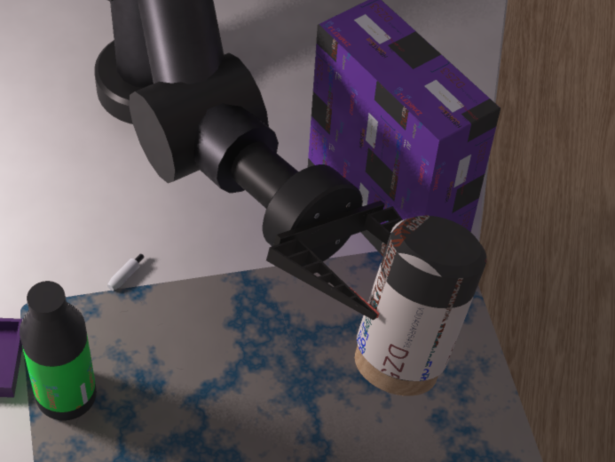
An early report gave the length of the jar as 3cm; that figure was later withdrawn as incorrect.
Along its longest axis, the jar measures 14cm.
